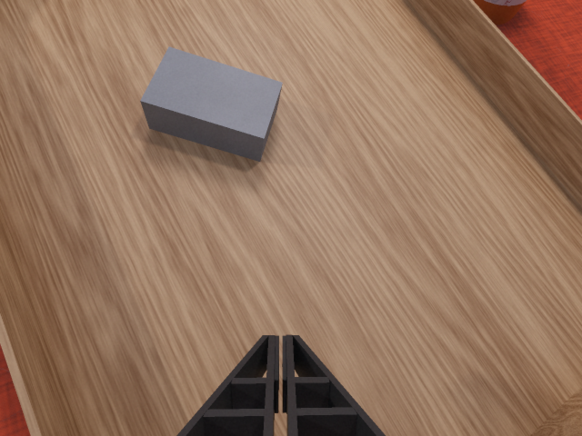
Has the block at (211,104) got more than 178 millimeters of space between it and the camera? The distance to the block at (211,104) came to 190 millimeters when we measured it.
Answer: yes
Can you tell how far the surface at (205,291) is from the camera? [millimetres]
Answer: 178 millimeters
